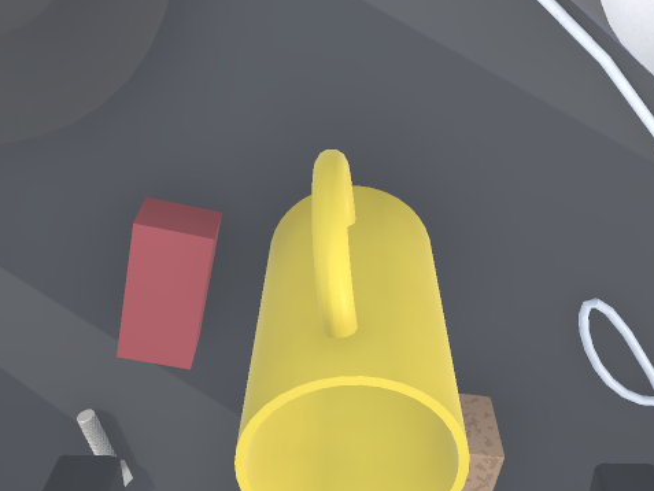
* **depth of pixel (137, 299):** 11.8 inches
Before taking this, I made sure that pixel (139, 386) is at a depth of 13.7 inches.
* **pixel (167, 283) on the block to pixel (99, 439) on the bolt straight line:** 4 inches
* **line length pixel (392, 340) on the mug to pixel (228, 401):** 6.1 inches
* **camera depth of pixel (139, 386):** 13.7 inches
